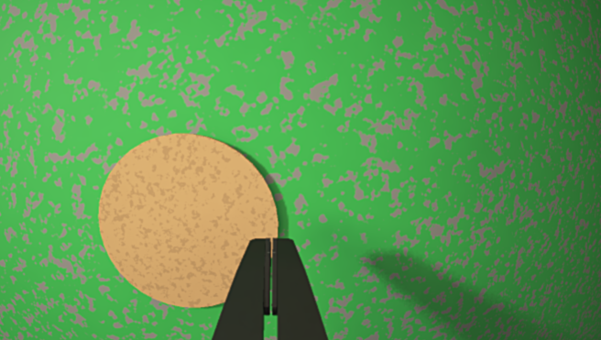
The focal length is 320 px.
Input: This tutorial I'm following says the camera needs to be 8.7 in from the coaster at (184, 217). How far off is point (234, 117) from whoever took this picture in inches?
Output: Around 6.5 in
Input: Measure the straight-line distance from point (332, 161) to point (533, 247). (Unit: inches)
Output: Around 8.2 in
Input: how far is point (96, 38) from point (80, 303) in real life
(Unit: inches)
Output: Around 6.6 in
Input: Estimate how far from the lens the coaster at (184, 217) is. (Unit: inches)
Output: Around 6.5 in
